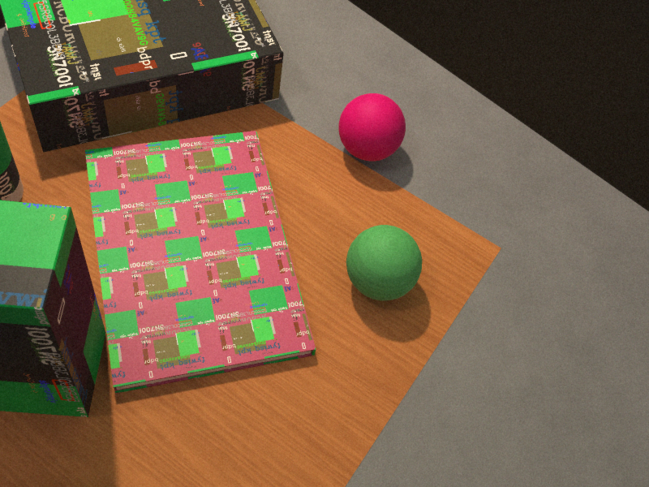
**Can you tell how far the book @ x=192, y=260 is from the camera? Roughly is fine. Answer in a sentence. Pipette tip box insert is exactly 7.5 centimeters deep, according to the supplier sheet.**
Seen from the camera, the book @ x=192, y=260 lies at a depth of 55 centimeters.

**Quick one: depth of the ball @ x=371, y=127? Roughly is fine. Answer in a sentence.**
The camera is separated from the ball @ x=371, y=127 by 60 centimeters.

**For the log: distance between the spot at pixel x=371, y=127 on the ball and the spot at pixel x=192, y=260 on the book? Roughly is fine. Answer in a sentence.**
Between the spot at pixel x=371, y=127 on the ball and the spot at pixel x=192, y=260 on the book, the distance is 18 centimeters.

